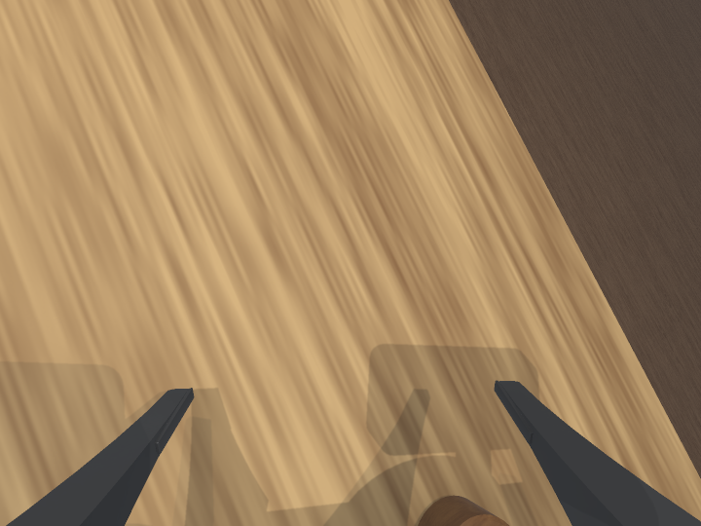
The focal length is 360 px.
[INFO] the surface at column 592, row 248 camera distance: 56.9 inches.
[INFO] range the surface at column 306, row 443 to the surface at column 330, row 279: 2.6 inches.
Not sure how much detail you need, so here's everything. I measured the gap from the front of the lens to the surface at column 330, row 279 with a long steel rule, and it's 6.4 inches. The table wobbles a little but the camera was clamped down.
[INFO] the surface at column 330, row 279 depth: 6.4 inches.
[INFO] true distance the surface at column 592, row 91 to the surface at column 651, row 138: 15.2 inches.
